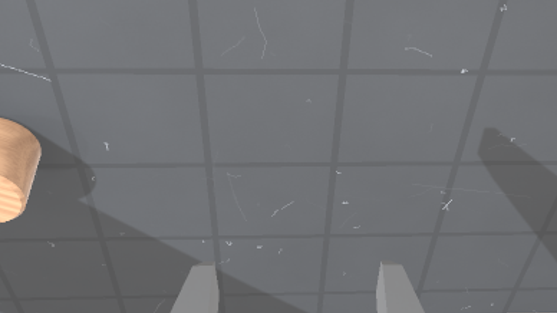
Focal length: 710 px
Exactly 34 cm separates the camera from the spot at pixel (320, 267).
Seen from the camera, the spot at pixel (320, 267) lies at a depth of 34 cm.
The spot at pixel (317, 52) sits 23.8 cm from the camera.
